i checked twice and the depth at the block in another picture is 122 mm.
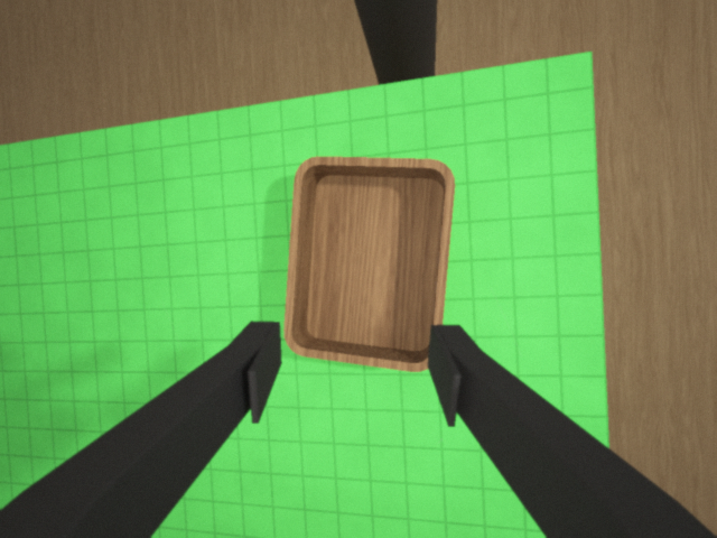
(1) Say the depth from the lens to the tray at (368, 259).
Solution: roughly 358 mm
